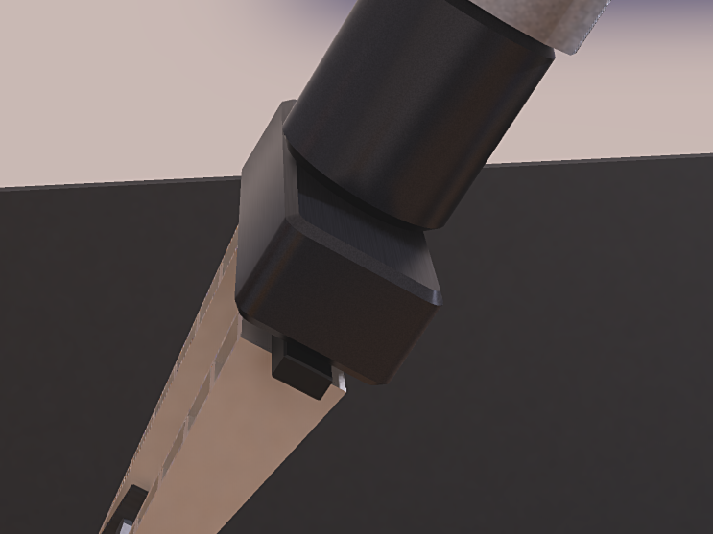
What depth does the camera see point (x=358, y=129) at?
Approx. 30.3cm.
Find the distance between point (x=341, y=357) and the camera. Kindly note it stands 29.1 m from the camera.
Roughly 29.1cm. The 29.1 m figure must have the wrong number or unit.
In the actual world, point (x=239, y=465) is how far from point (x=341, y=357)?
Approx. 4.1cm.
